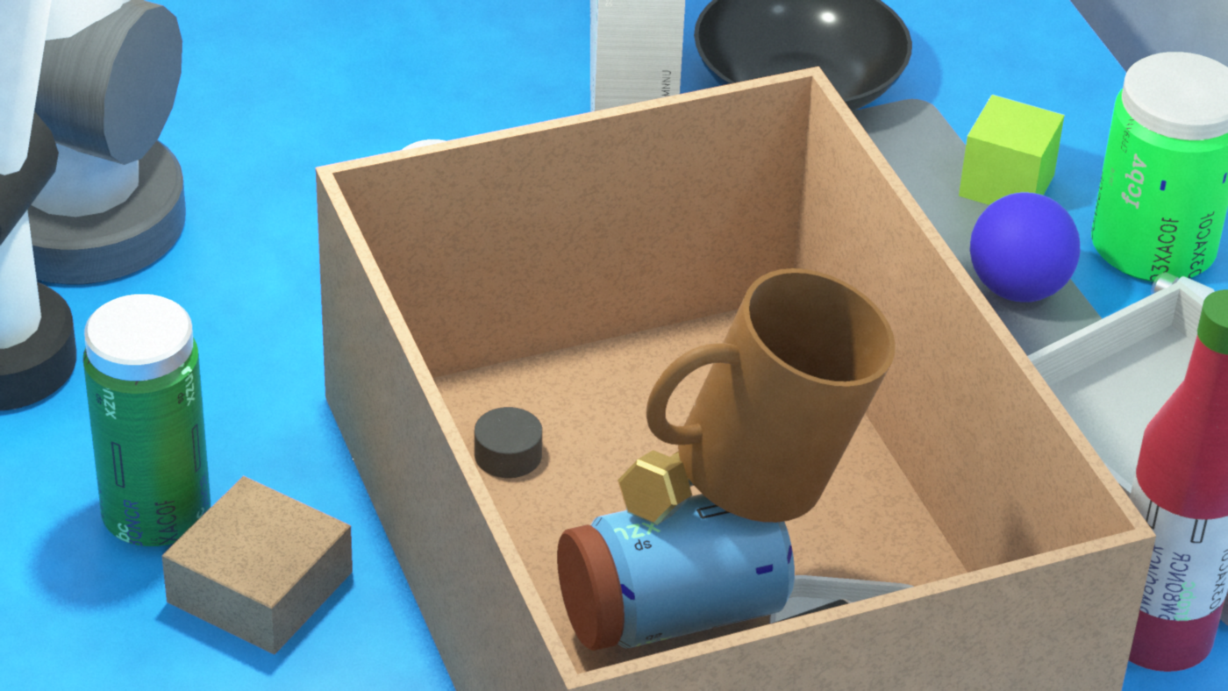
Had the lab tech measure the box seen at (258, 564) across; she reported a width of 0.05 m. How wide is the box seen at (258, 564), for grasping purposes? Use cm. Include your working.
True size = 5.0 cm, as given
Answer: 5.0 cm
